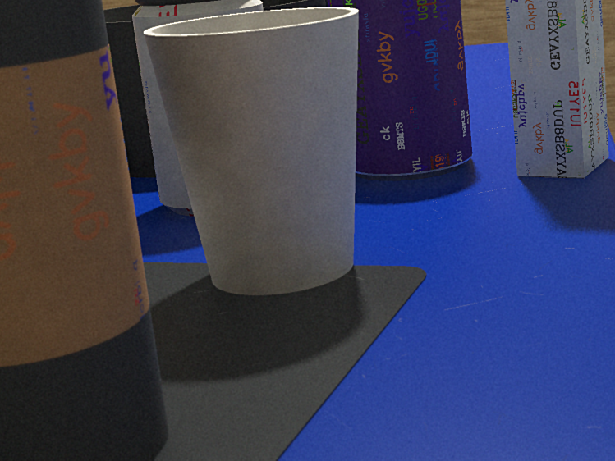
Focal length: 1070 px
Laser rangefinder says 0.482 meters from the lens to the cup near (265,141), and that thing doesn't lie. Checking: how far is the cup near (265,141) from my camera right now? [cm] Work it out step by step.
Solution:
Distance from the camera ≈ 48.2 cm, as given
Answer: 48.2 cm
